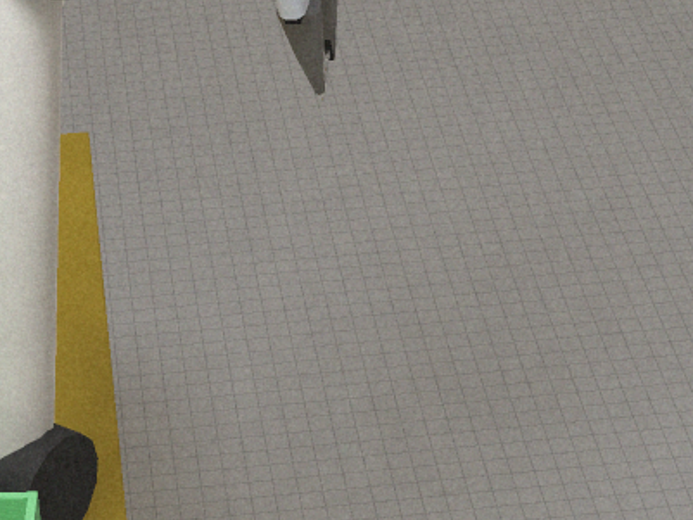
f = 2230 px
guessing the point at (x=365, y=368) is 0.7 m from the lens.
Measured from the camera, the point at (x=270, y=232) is 3.7 m away.
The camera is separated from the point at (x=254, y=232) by 3.7 m.
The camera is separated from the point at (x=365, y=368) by 3.4 m.
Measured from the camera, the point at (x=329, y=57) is 2.1 m away.
